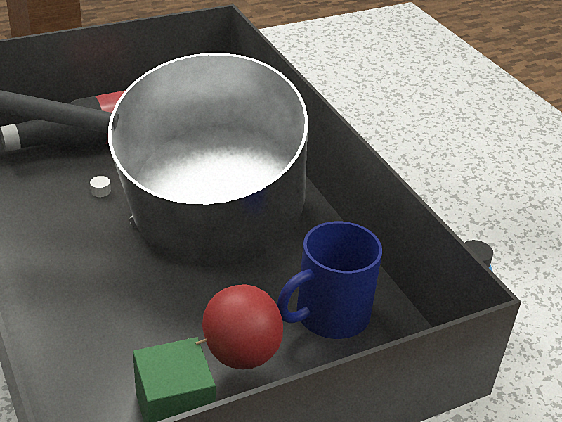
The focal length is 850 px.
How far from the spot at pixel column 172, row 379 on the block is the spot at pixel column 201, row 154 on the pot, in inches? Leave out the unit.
13.3
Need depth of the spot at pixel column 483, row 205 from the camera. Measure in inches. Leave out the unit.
39.9
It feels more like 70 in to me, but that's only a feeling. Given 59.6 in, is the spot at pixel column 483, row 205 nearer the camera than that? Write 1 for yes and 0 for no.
1
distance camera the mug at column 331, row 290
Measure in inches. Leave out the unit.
31
